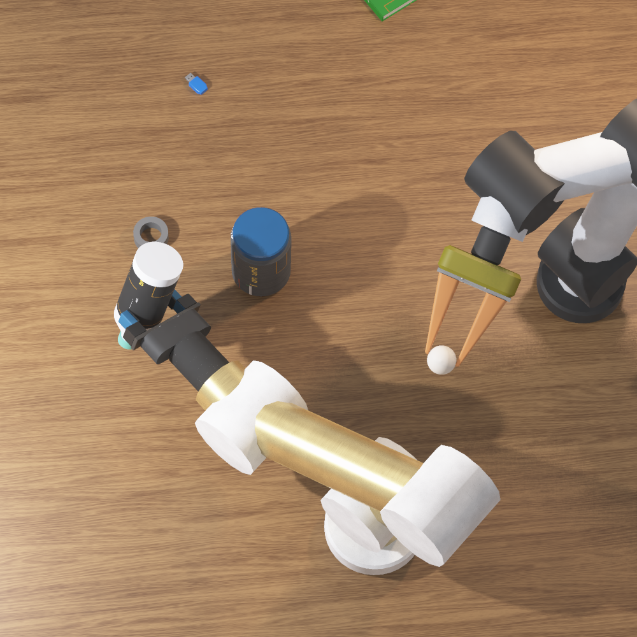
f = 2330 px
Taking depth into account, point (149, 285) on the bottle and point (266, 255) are 0.7 ft apart.
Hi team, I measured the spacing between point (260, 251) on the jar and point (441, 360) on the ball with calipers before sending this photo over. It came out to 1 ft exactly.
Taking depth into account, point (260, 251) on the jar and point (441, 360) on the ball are 1 ft apart.
